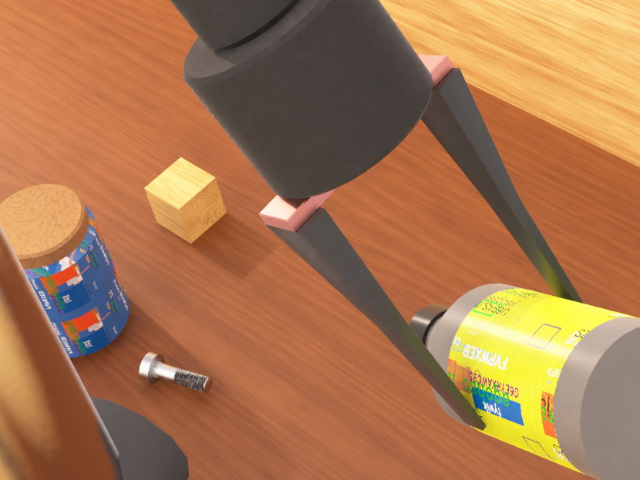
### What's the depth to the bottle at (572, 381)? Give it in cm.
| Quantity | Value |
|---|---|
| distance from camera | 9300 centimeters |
It looks closer to 51.9 centimeters, so I'd double-check that 9300 centimeters.

